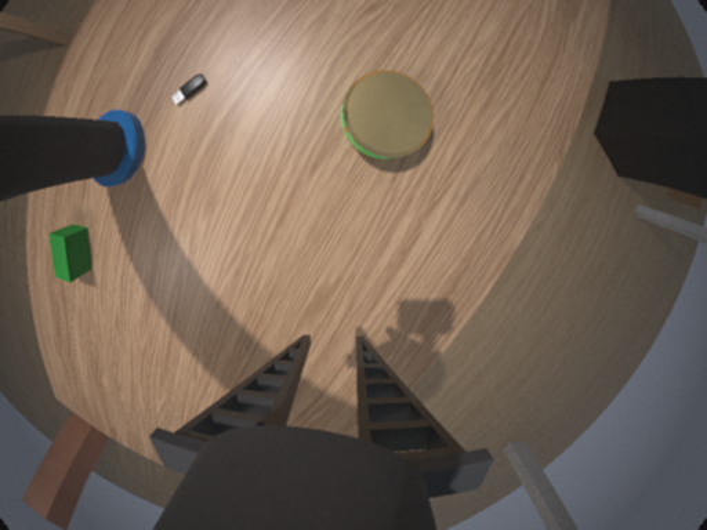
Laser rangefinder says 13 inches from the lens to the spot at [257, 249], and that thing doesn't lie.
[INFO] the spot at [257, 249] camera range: 13 inches.
